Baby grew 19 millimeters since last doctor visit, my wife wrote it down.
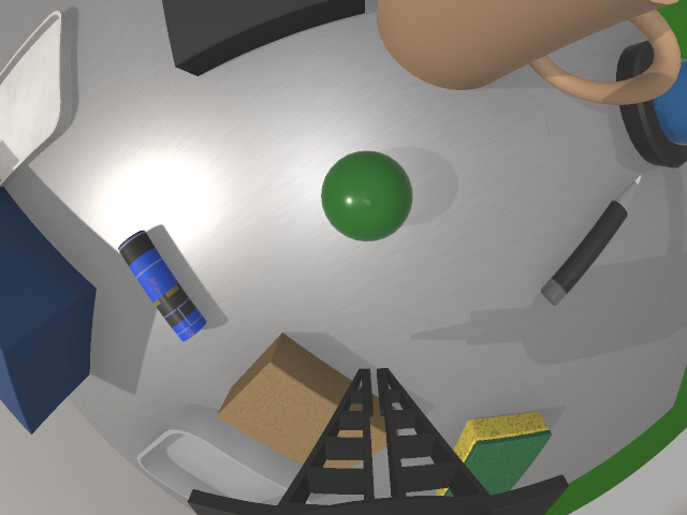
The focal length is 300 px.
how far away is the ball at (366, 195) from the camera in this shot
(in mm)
110
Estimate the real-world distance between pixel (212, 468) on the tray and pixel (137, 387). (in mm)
115
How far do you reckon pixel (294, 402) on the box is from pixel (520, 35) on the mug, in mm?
190
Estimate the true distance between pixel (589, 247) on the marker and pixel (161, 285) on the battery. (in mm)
253
